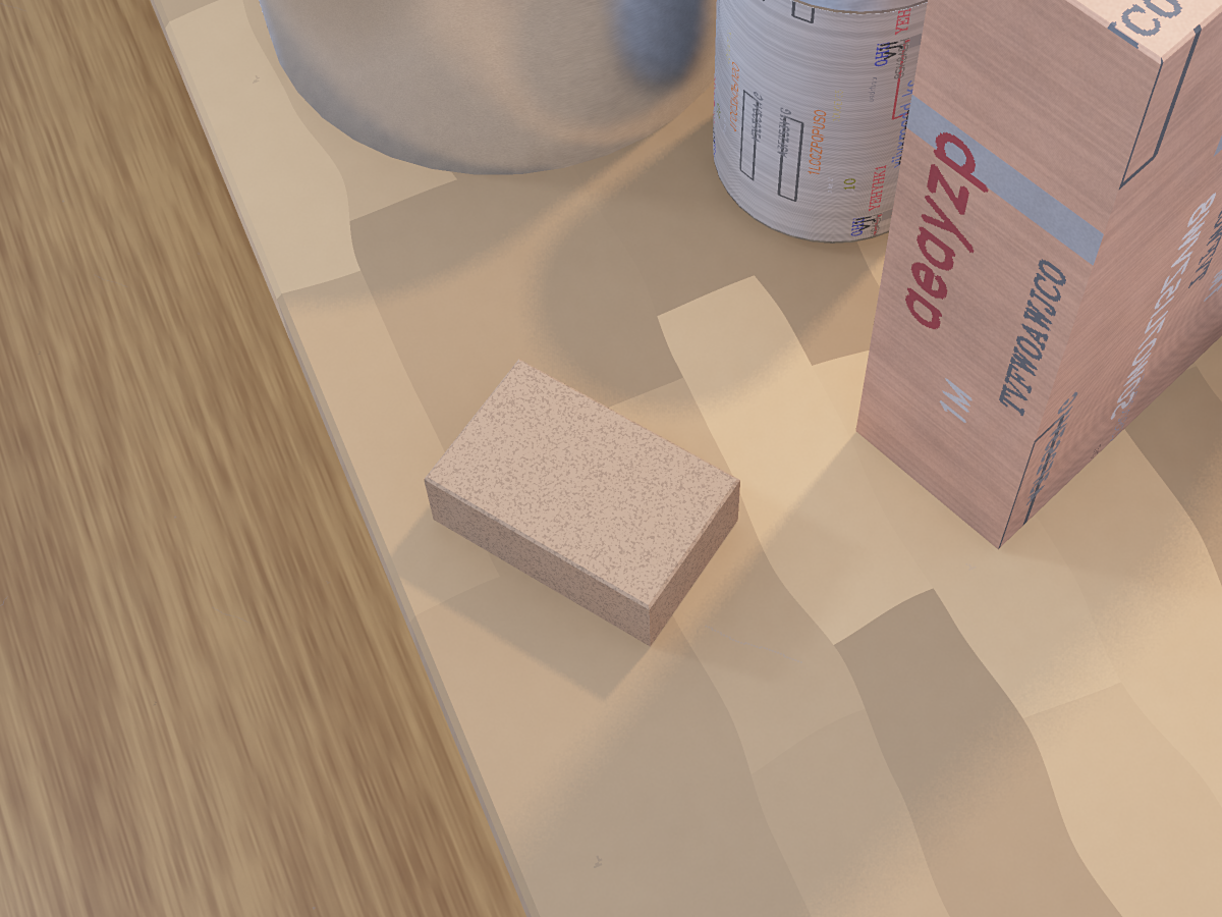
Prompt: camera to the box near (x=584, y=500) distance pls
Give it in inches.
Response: It's 20.1 in away.

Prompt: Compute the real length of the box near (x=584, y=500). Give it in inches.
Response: around 3 in

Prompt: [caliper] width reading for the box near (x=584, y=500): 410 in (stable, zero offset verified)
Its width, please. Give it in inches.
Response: That 410 in doesn't fit this picture. I'd estimate 2 in.

